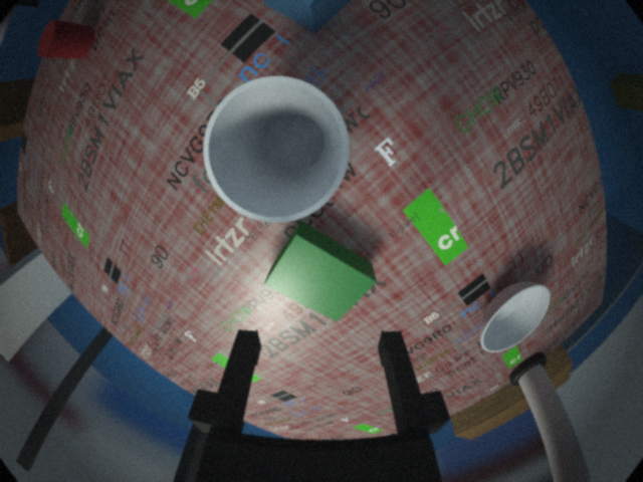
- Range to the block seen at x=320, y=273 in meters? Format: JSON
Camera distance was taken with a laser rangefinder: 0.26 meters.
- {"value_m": 0.26}
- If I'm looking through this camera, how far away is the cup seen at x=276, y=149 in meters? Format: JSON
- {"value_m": 0.236}
